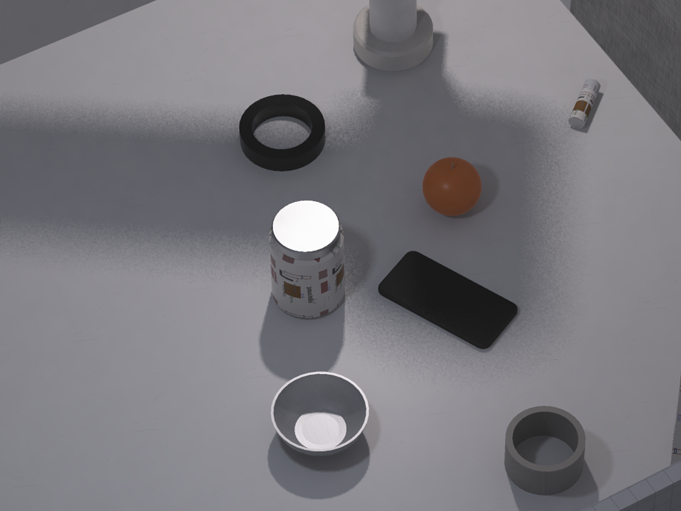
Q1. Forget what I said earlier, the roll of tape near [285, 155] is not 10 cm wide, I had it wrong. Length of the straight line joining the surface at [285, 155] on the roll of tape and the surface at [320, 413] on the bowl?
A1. around 38 cm

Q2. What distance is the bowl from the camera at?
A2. around 346 cm

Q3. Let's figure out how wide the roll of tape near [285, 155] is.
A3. around 11 cm

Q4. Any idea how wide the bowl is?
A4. around 11 cm

